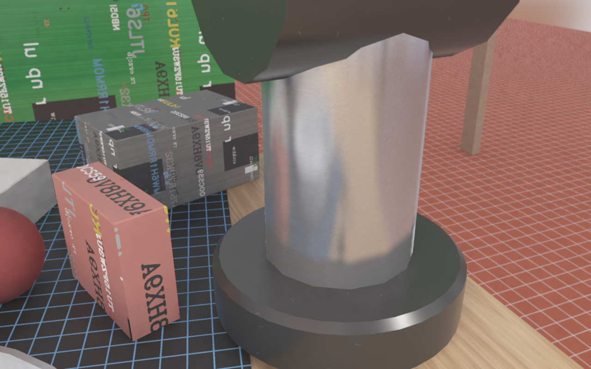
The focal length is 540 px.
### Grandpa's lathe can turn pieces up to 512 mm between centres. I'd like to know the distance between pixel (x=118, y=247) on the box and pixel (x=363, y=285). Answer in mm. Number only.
121

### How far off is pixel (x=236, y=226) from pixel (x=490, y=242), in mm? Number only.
1373

